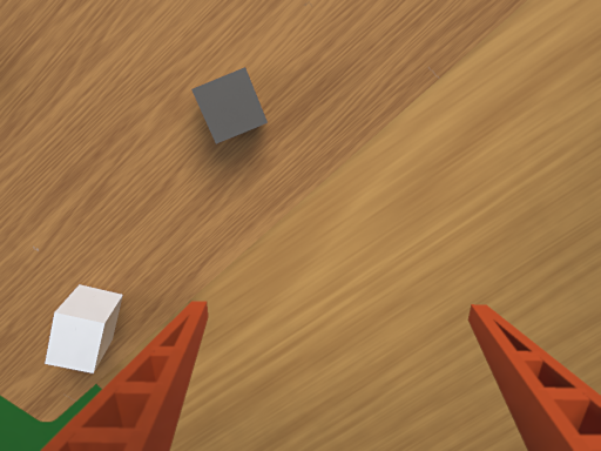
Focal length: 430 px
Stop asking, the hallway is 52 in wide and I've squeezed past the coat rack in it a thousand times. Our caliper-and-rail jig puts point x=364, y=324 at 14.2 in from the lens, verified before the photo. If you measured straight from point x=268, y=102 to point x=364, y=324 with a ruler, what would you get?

approximately 7.7 in

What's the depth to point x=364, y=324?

14.2 in

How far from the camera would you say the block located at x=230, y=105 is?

approximately 10.2 in

